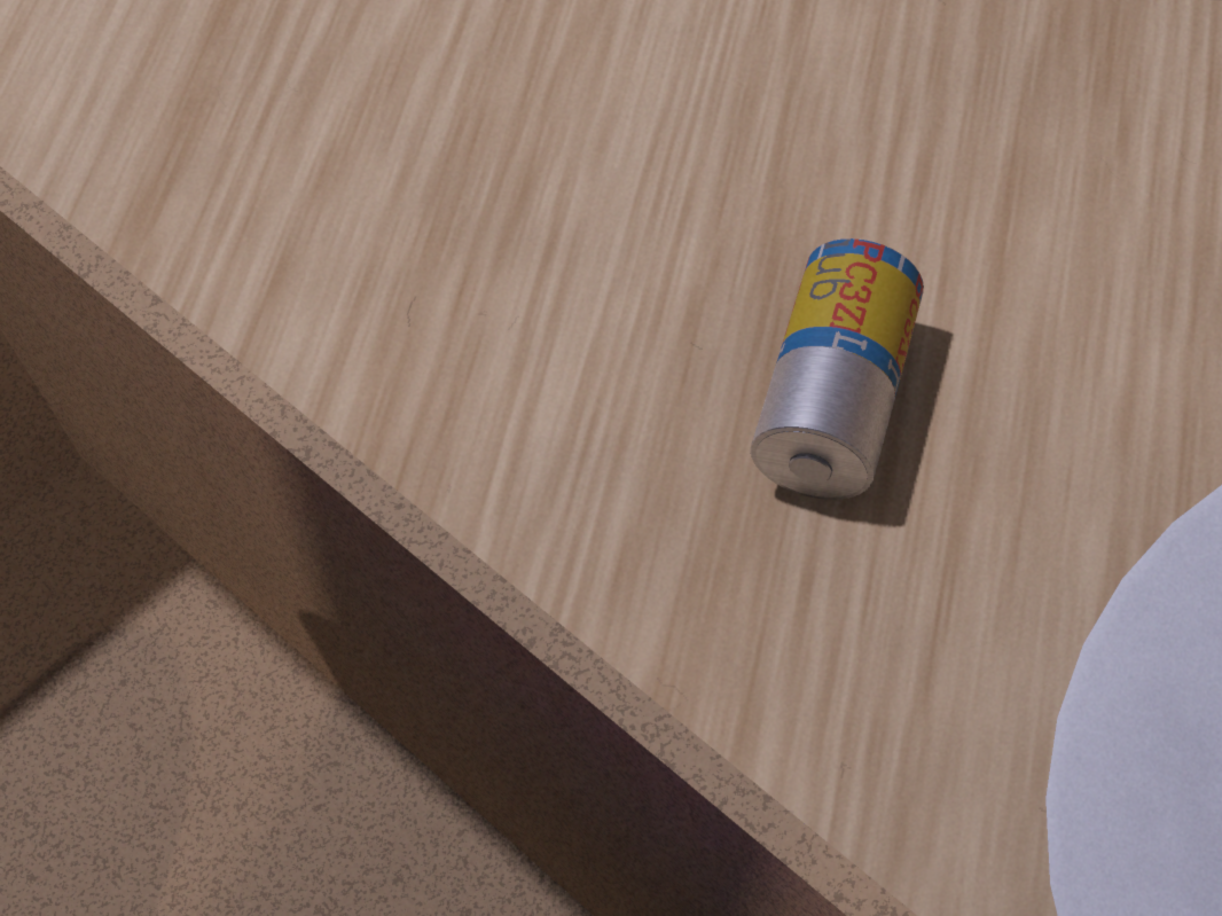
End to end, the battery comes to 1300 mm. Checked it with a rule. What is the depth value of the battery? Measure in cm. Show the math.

1300 mm can't be right, so I'll go by the picture.
Real size ≈ 5.6 cm
Edge pixels: (802, 495), (875, 242)
Size in pixels = √((875 − 802)² + (495 − 242)²) = 263 px
Focal length ≈ 2080 px
Depth = focal length × real size ÷ size in pixels = 2080 × 5.6 ÷ 263 = 44.3 cm
